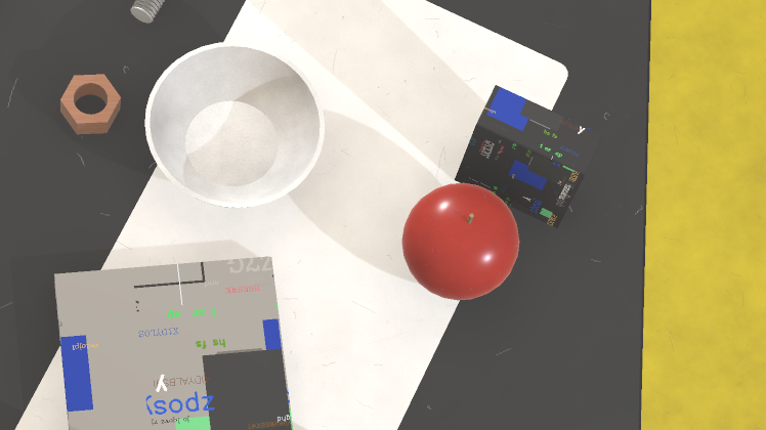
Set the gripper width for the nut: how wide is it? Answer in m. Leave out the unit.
0.04
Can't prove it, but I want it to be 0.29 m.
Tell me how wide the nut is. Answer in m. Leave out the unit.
0.04
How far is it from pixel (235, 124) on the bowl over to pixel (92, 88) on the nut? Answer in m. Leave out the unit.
0.09
